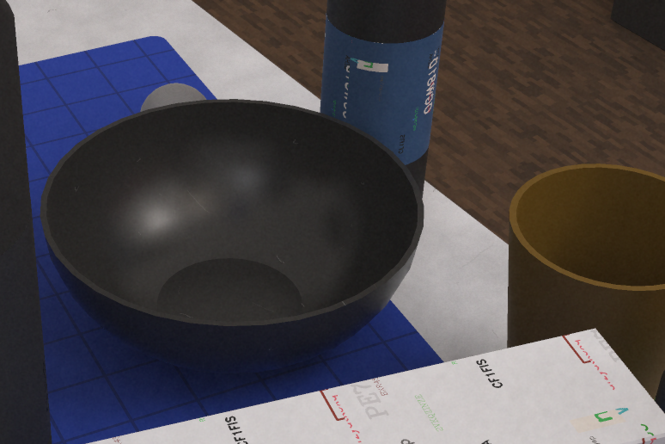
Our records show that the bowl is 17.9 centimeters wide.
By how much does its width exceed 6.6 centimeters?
11.3 centimeters
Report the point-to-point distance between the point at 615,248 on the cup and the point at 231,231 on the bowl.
Roughly 20.6 centimeters
